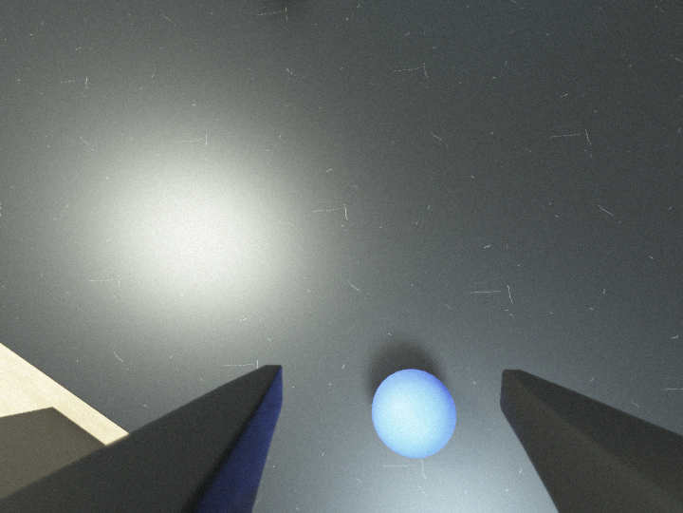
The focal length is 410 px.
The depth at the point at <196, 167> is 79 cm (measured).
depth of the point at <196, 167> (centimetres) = 79
